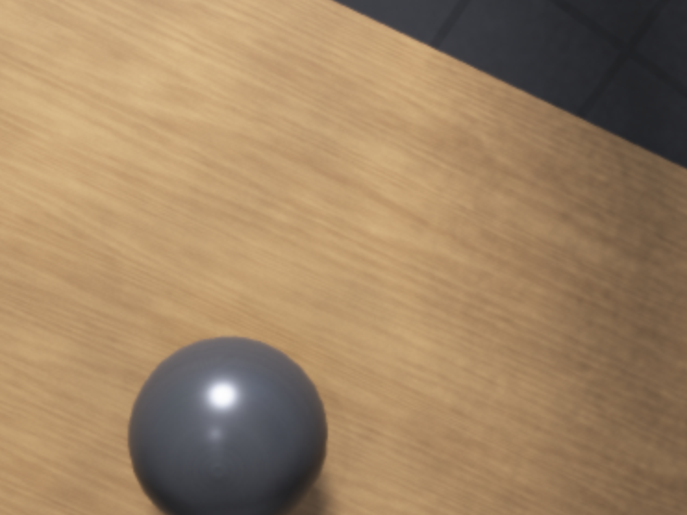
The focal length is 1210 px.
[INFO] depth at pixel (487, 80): 41.4 cm.
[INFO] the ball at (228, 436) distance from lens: 37 cm.
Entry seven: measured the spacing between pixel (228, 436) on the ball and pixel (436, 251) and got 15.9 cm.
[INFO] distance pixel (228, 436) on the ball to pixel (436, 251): 15.9 cm.
